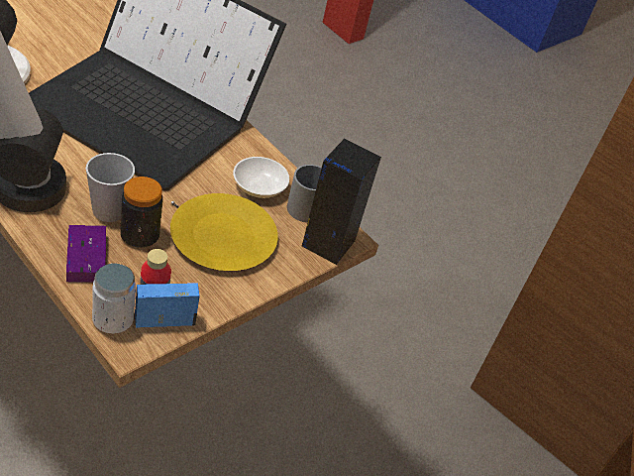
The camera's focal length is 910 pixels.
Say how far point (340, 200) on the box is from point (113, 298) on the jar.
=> about 0.4 metres
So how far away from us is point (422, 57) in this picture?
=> about 3.4 metres
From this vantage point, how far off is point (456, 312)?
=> about 2.5 metres
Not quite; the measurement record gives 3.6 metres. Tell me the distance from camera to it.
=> 3.6 metres
